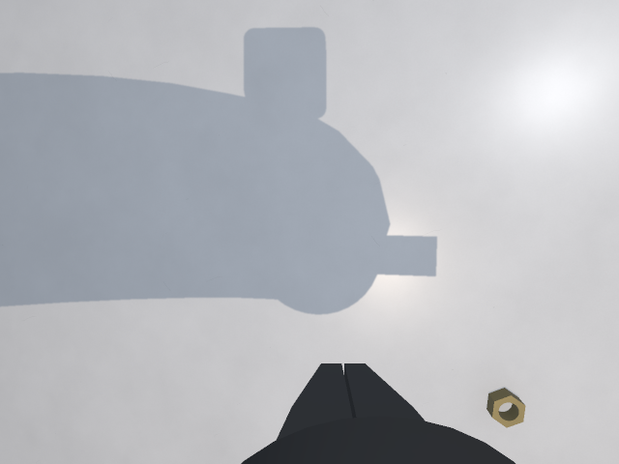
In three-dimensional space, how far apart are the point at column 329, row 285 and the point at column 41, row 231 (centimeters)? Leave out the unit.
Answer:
22.3
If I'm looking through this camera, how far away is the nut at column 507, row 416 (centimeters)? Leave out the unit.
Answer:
23.6
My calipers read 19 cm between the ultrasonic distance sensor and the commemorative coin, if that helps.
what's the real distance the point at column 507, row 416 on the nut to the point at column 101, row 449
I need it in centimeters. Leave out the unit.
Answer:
30.3
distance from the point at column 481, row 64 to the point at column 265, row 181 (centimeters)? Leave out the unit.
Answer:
15.7
